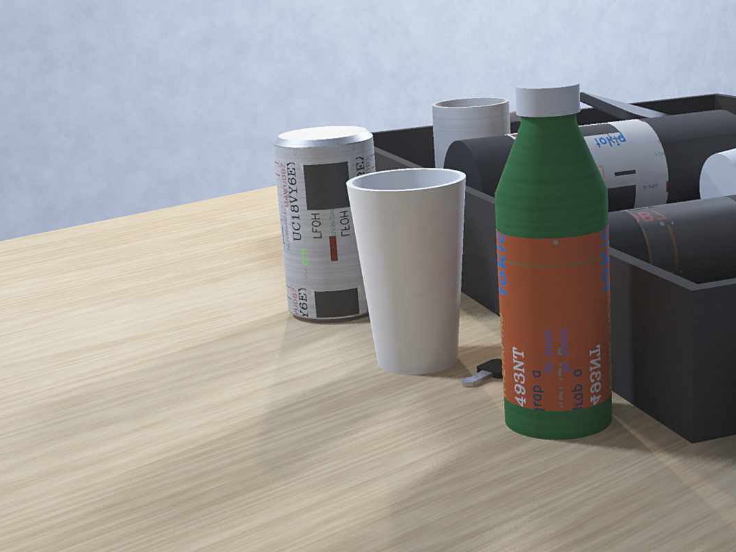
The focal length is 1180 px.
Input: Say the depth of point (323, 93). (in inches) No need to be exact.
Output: It's roughly 128 inches from the lens.
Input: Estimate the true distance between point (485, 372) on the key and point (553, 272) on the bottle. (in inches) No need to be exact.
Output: roughly 5 inches
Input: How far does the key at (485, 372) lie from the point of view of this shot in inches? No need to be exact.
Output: Somewhere near 26 inches.
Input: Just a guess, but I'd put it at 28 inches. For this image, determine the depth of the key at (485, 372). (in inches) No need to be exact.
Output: 26 inches.
